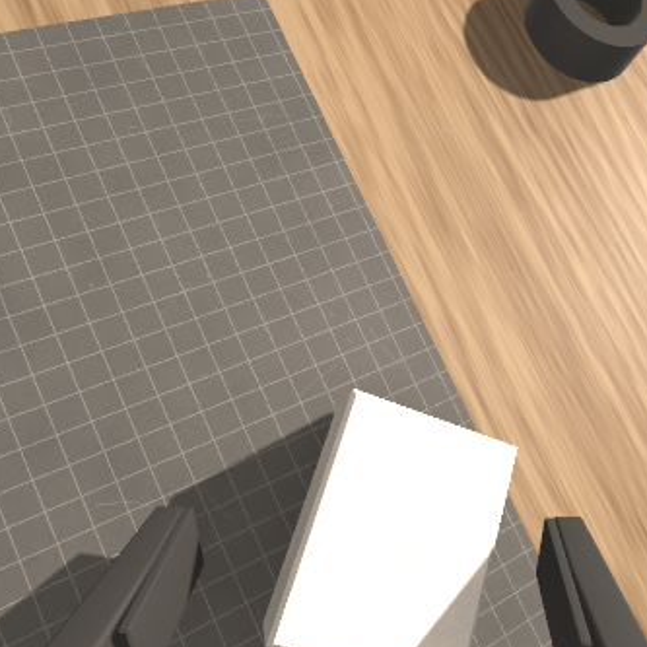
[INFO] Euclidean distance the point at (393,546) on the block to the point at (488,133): 6 inches
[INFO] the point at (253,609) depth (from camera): 5.9 inches
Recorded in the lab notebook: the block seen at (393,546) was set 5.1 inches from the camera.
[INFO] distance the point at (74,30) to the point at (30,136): 1.6 inches
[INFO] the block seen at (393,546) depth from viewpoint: 5.1 inches
